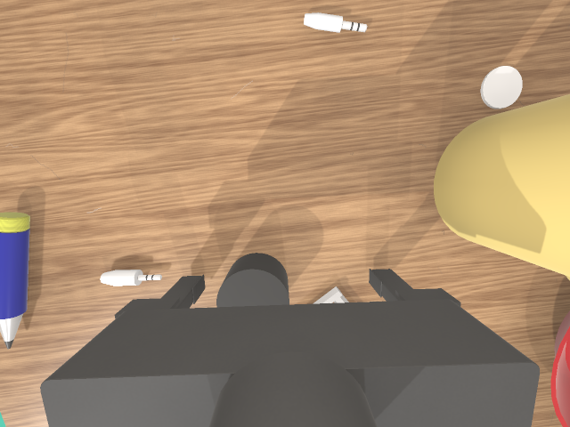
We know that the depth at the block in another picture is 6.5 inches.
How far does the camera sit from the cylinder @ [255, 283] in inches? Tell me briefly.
Estimated at 5.1 inches.
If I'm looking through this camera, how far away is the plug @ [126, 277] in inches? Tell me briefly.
The camera is 5.7 inches from the plug @ [126, 277].
